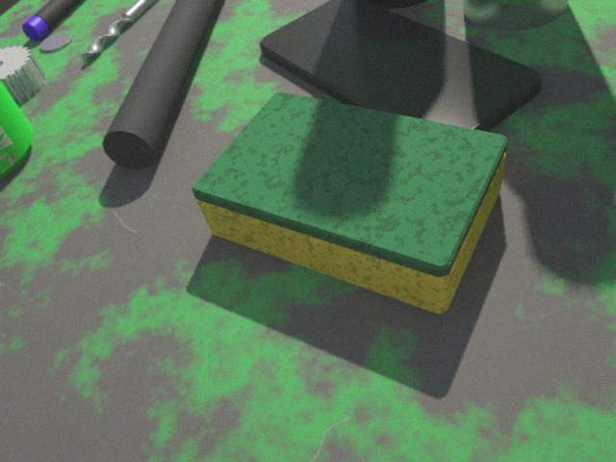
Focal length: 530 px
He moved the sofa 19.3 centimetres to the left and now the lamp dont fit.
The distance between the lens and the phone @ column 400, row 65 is 27.7 centimetres.
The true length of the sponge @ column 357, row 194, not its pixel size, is 10.6 centimetres.
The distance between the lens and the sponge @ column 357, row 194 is 19.3 centimetres.
